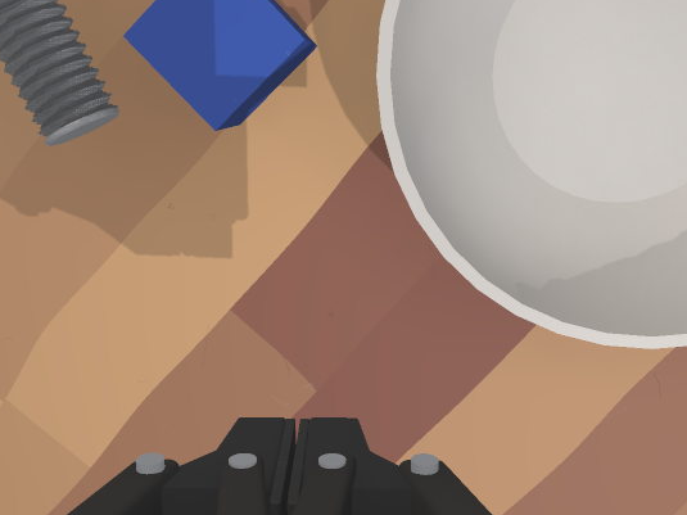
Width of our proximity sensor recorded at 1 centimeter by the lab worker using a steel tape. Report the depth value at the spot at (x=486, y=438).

About 22.3 centimeters

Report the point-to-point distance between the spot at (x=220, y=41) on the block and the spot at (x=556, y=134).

About 8.9 centimeters

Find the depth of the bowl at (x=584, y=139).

About 19.8 centimeters

